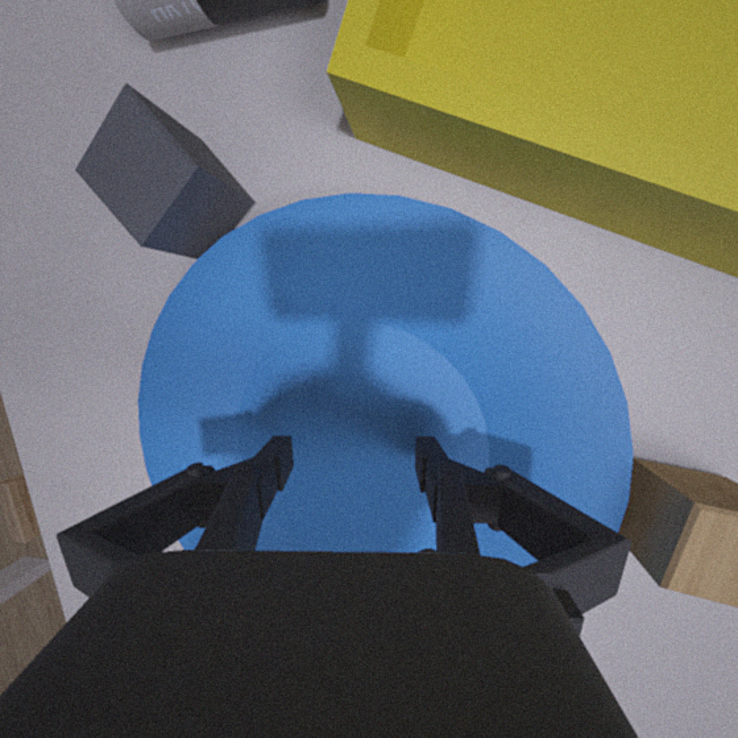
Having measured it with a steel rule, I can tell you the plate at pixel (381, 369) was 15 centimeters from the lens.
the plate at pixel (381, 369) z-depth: 15 centimeters
